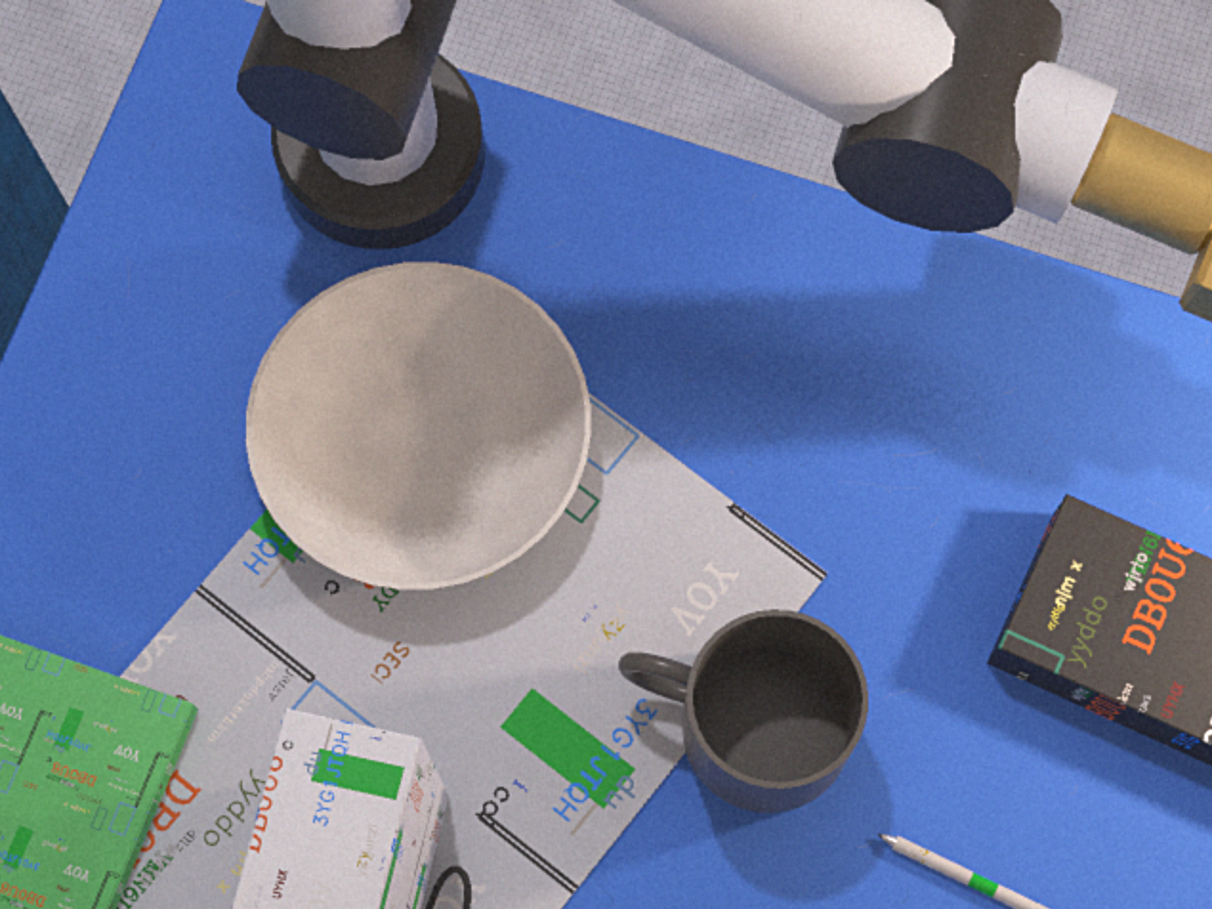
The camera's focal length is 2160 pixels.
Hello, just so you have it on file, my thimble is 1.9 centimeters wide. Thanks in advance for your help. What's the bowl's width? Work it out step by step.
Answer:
Depth ≈ 111.3 cm
Endpoints: (246, 439), (589, 412)
Size in pixels = √((589 - 246)² + (439 - 412)²) = 344 px
True size = depth × size in pixels / focal length = 111.3 × 344 / 2160 = 17.7 cm
